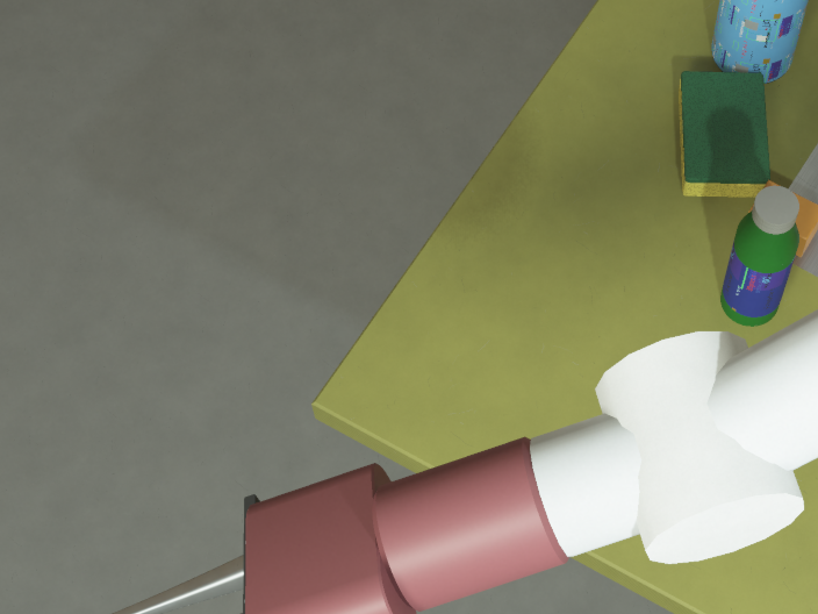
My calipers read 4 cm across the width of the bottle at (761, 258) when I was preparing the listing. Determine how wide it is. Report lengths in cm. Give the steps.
Physical size = 4.0 cm, as given
So the width is 4.0 cm.
